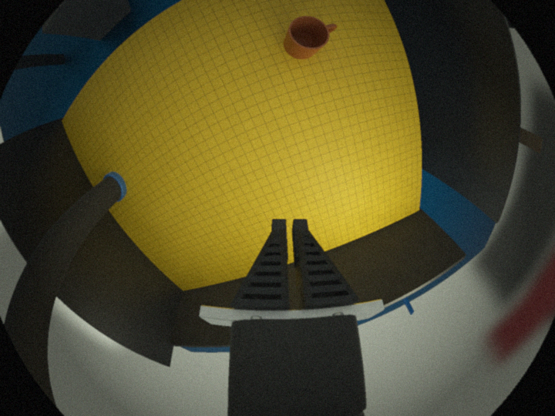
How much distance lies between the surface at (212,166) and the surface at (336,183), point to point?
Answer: Around 30.8 centimeters.
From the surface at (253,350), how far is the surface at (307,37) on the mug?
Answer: 46 centimeters
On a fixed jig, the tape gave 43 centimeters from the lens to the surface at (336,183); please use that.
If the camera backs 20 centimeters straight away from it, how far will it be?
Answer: That would be 63 centimeters.
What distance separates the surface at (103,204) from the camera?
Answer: 29.3 centimeters from the camera.
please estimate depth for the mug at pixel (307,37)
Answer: Depth: 24.9 centimeters.
